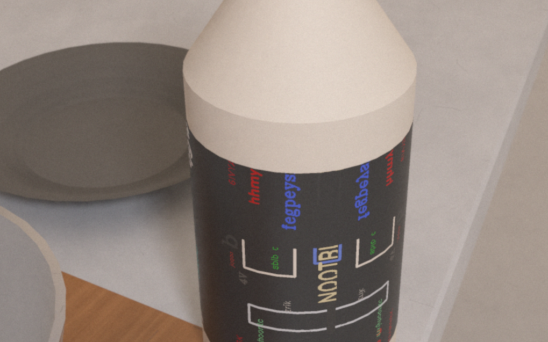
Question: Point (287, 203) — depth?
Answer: Around 27.1 cm.

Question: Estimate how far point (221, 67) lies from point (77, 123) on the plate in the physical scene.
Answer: Around 21.8 cm.

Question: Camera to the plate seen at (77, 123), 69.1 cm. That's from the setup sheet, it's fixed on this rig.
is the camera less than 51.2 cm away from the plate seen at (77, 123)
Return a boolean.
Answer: False

